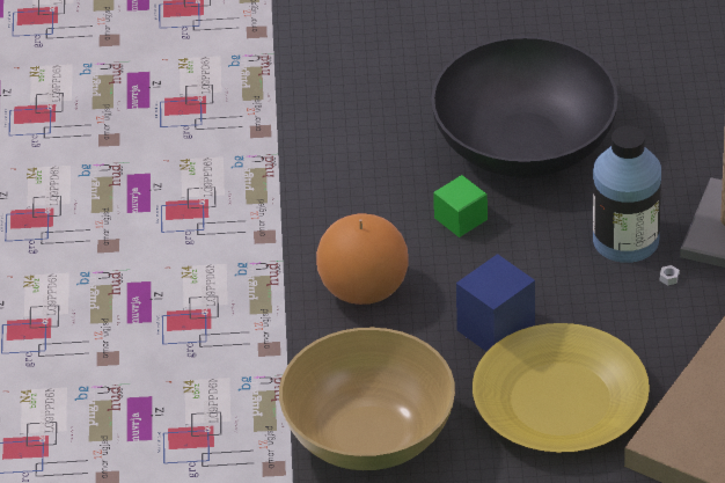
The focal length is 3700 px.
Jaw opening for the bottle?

About 0.06 metres.

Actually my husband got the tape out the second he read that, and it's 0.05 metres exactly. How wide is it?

0.05 metres.

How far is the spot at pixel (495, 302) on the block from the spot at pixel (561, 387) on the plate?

About 0.08 metres.

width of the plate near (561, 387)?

About 0.13 metres.

